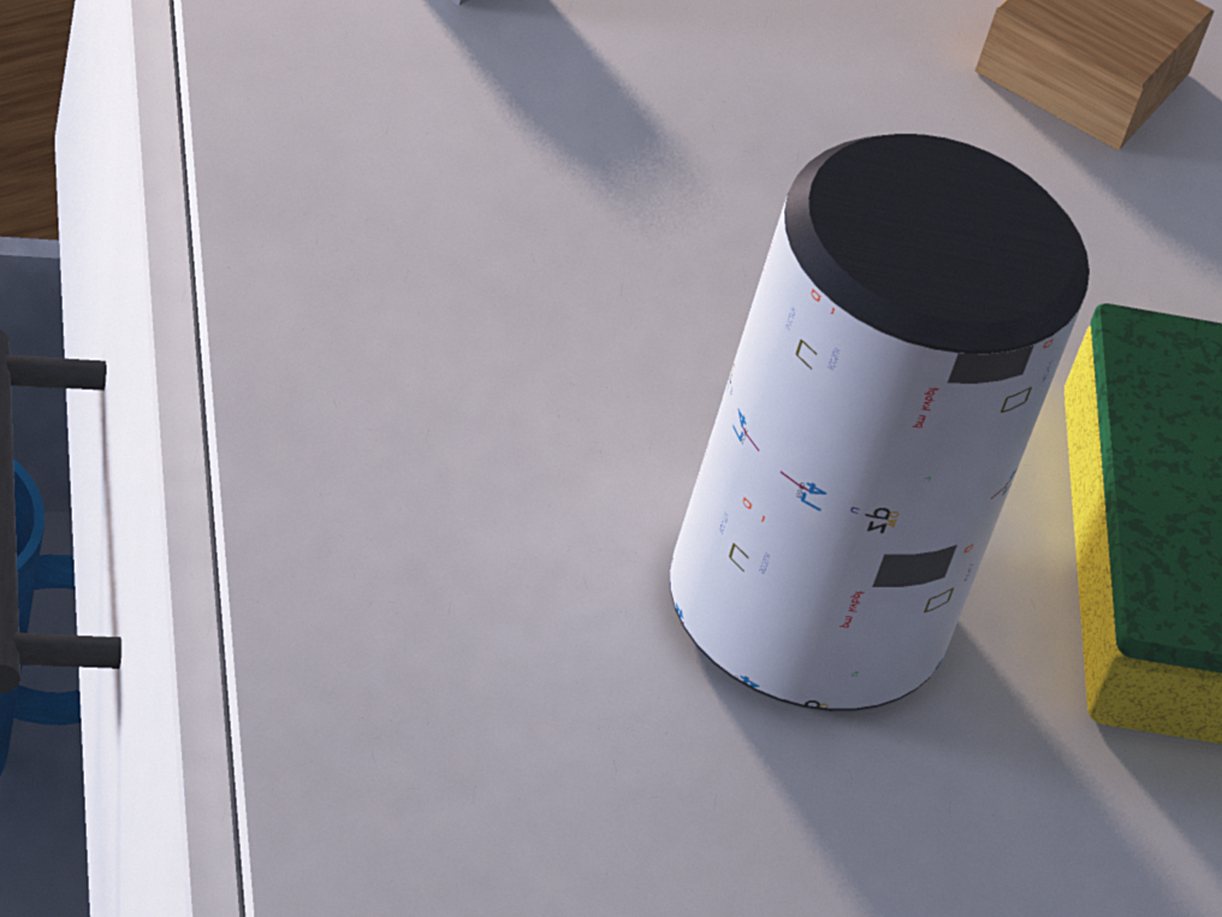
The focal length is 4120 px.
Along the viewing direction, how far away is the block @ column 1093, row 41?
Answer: Maybe 1084 millimetres.
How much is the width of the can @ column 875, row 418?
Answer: Somewhere near 65 millimetres.
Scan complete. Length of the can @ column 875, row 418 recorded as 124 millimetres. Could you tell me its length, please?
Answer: 124 millimetres end to end.
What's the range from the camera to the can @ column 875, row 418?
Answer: It's 804 millimetres away.
